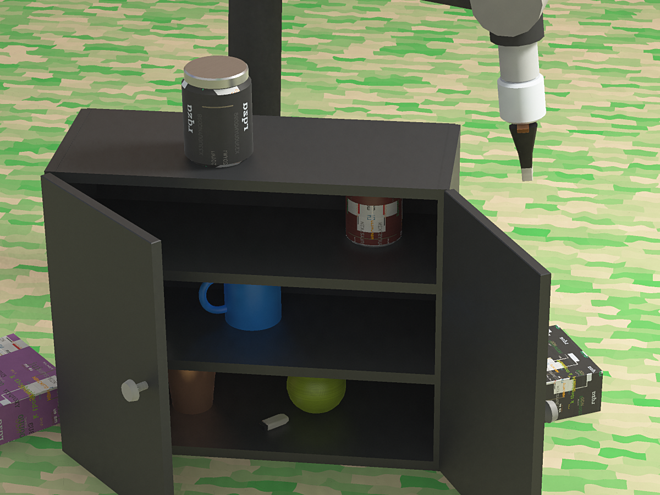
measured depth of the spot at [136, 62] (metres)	4.02
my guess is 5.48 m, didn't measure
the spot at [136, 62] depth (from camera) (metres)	4.02
